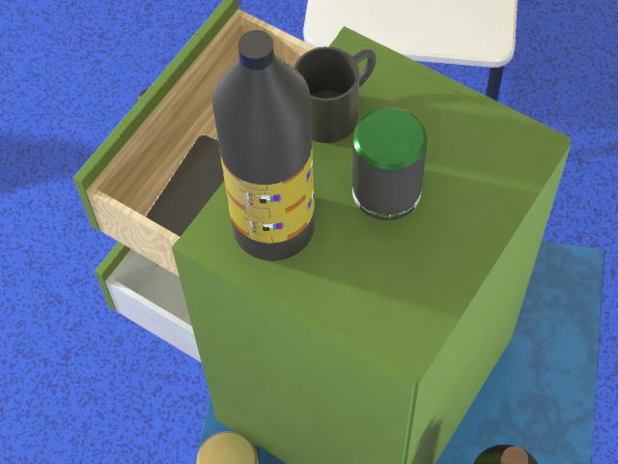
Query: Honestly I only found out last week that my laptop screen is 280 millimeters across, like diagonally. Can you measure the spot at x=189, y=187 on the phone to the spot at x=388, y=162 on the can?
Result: 340 millimeters
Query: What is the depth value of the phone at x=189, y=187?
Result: 1453 millimeters
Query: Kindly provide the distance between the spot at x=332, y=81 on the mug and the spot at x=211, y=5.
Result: 1873 millimeters
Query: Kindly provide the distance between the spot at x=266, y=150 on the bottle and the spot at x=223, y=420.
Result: 733 millimeters
